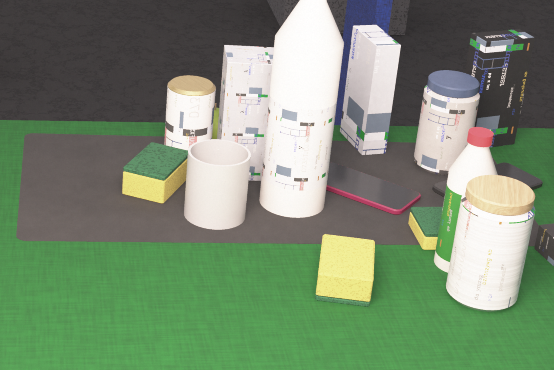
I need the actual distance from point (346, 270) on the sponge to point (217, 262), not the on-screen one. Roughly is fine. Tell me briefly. They're about 17 centimetres apart.
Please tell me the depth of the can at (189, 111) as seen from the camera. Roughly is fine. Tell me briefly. Approximately 170 centimetres.
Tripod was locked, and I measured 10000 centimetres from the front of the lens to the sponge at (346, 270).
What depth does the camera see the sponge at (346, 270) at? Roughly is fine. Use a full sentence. About 147 centimetres, going by the photo. Is 10000 centimetres a typo?
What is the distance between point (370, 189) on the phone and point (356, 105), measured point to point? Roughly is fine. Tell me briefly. 17 centimetres
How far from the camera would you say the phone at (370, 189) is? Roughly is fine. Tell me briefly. Approximately 174 centimetres.
